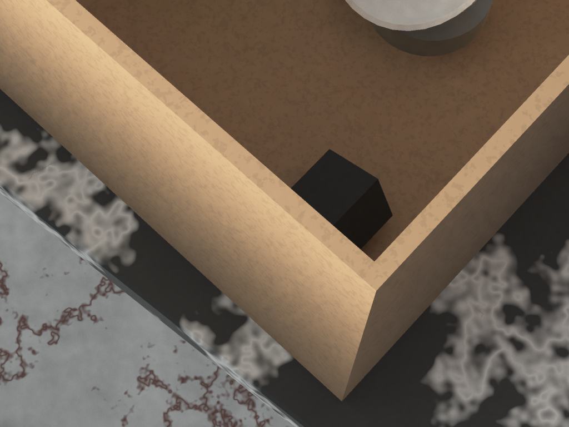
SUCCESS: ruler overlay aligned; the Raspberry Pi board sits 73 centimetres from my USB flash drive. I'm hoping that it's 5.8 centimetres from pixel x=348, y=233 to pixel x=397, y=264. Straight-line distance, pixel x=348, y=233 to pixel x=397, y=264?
19.8 centimetres.
